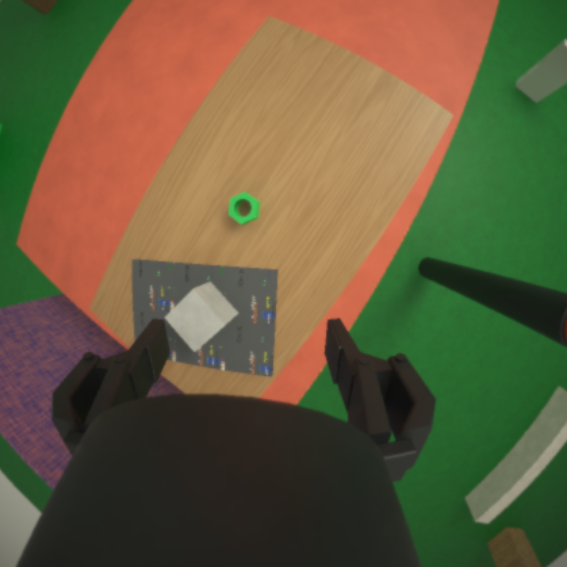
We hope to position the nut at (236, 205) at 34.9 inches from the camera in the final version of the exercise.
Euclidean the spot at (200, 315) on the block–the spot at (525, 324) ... 23.9 inches.
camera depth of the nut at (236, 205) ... 16 inches.
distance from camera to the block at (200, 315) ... 14.9 inches.
